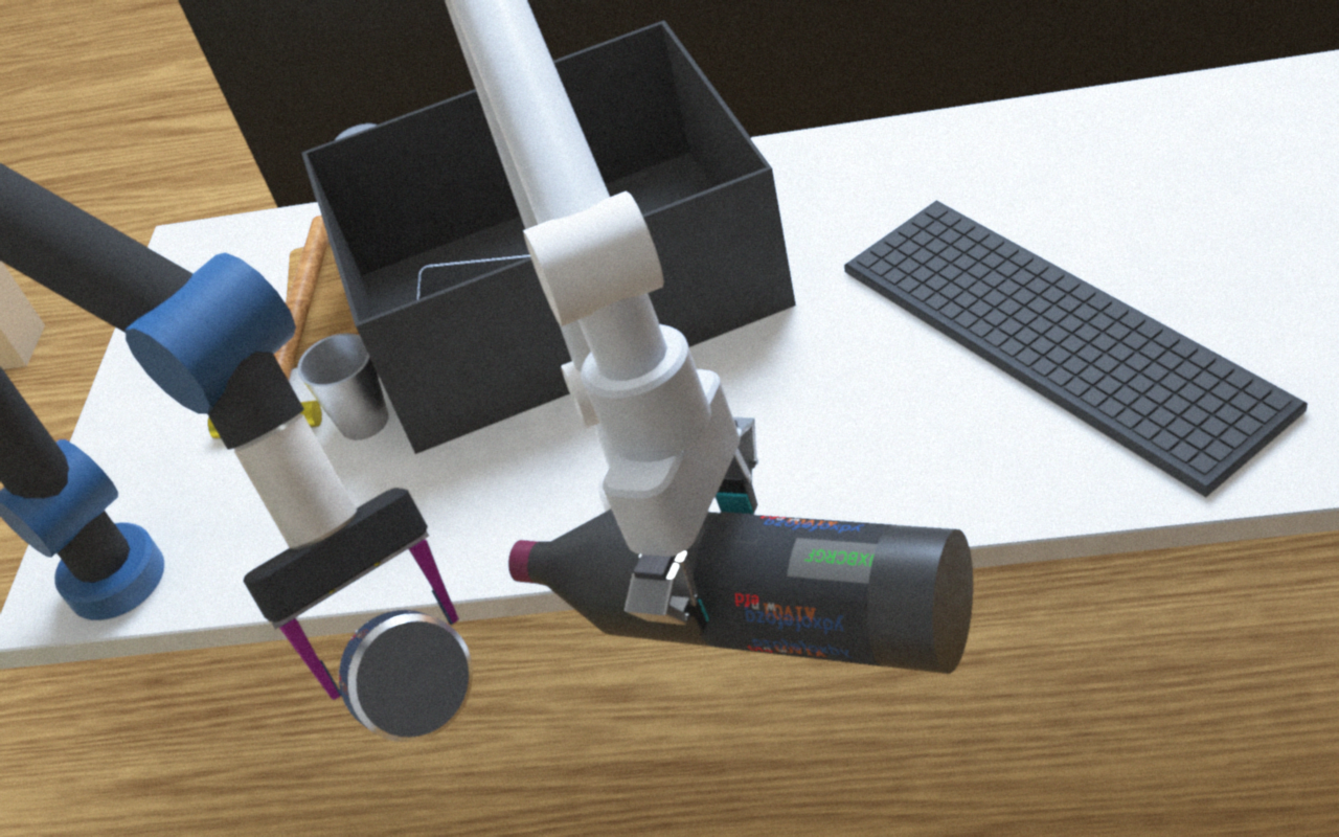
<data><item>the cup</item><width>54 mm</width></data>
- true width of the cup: 54 mm
